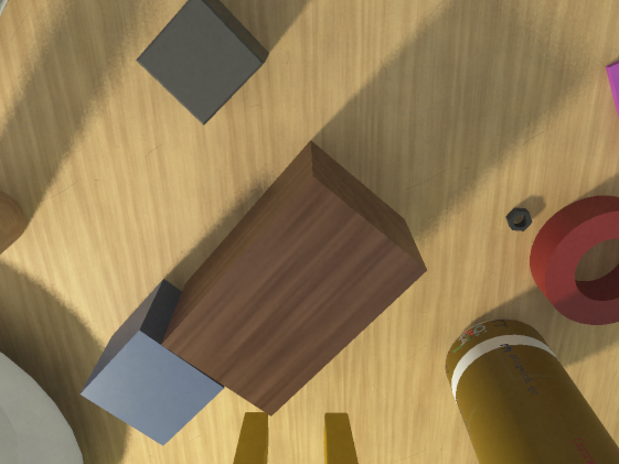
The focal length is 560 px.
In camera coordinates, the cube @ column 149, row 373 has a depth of 24.2 cm.
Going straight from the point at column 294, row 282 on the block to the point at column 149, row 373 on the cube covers 8 cm.
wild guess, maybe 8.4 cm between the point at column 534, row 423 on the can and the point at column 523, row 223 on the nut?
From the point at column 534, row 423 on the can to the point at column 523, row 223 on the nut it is 9.2 cm.
